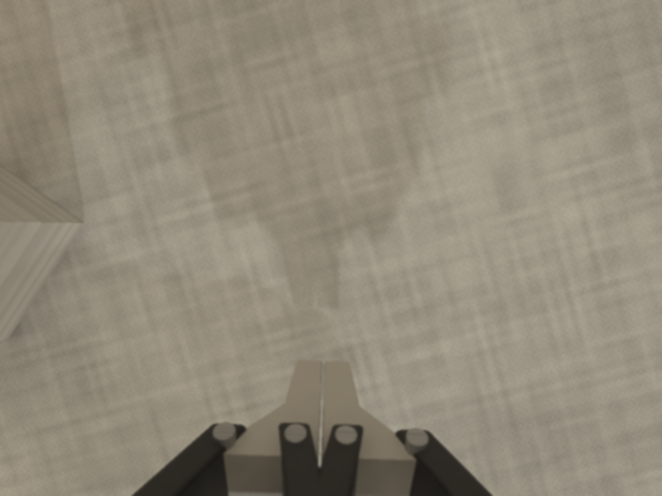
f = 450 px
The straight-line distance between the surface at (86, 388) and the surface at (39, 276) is 39mm.
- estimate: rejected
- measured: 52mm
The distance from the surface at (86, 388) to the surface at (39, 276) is 52mm.
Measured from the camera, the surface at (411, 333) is 187mm away.
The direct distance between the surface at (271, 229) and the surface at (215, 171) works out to 34mm.
